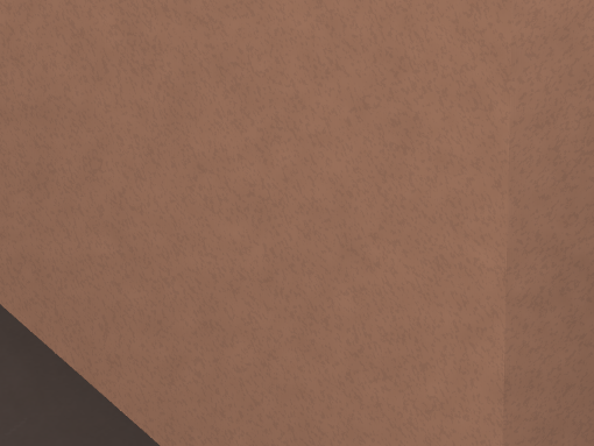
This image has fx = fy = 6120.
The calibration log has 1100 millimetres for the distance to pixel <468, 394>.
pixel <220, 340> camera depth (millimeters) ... 1169
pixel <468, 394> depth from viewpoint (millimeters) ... 1100
